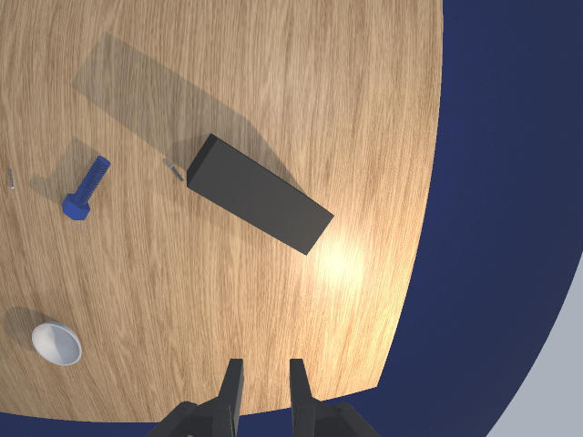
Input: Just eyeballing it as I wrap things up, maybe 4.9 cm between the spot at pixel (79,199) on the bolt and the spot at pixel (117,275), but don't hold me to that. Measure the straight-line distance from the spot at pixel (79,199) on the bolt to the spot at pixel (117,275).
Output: roughly 12.1 cm
